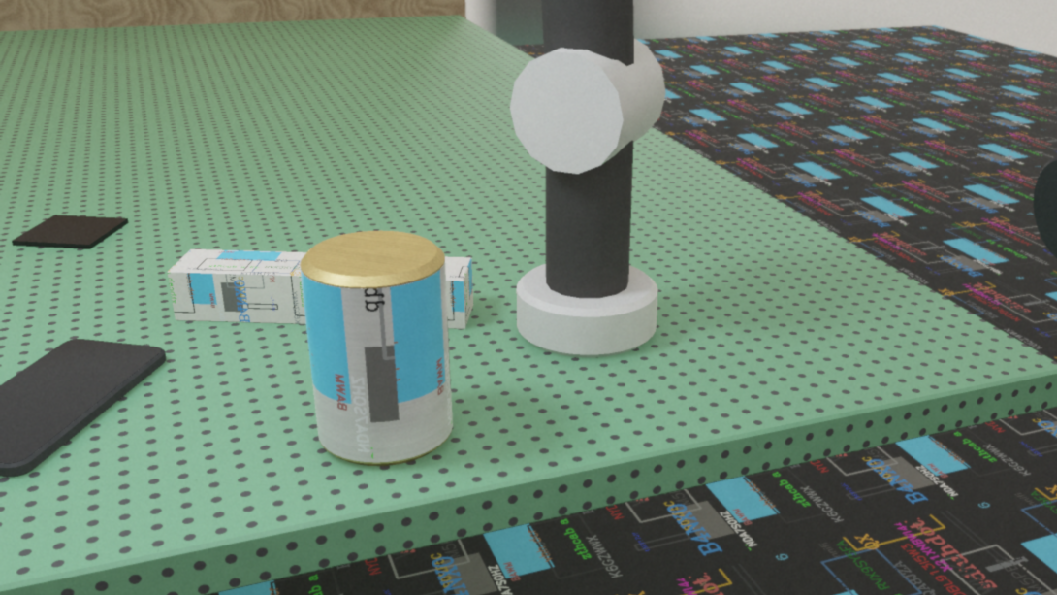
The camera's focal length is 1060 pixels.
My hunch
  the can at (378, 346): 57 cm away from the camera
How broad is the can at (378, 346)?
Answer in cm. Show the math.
Distance from the camera ~ 55.7 cm
Opposite edges: (310, 353), (448, 343)
Apparent size = sqrt((448 - 310)**2 + (353 - 343)**2) = 138 px
Real size = distance from the camera * apparent size / focal length = 55.7 * 138 / 1060 = 7.3 cm
